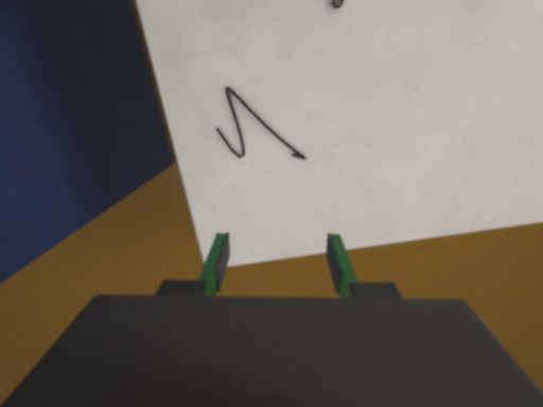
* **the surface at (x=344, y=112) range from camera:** 33.4 centimeters
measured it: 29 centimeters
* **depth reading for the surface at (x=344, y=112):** 29 centimeters
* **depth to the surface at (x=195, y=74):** 28.1 centimeters
